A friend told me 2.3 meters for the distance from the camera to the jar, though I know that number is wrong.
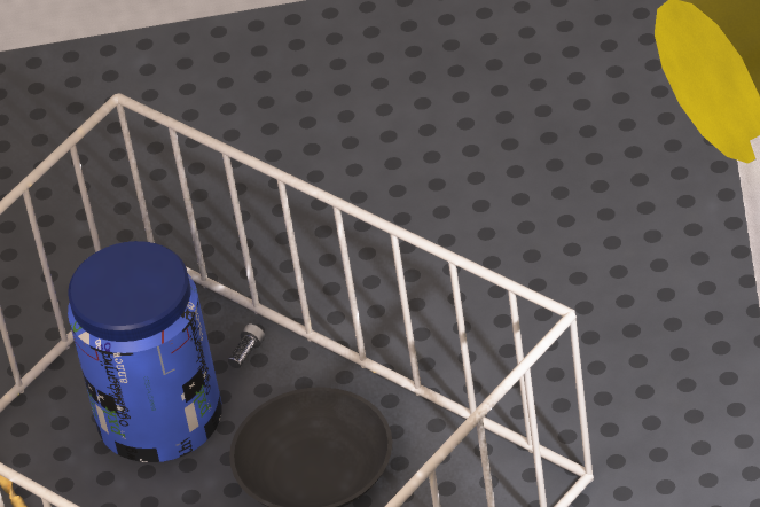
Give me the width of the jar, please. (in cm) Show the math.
Depth ≈ 236.8 cm
Edges: (81, 367), (206, 336)
Size in pixels = √((206 - 81)² + (367 - 336)²) = 129 px
Focal length ≈ 3620 px
Actual size = depth × size in pixels / focal length = 236.8 × 129 / 3620 = 8.4 cm
